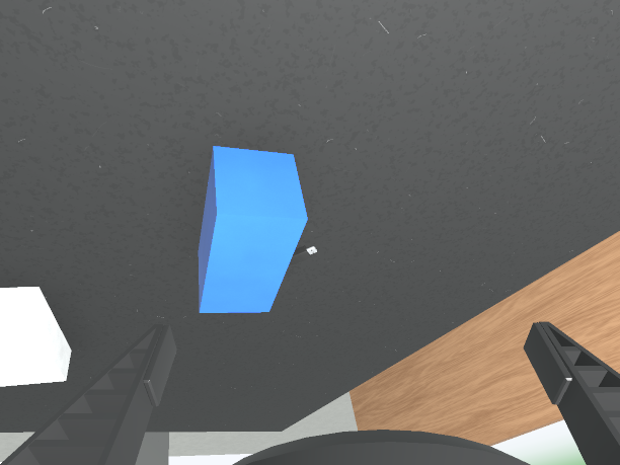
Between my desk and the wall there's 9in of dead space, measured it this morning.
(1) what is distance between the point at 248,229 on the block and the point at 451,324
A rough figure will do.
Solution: ~16in
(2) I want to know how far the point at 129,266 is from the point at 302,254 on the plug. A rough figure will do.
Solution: ~6in
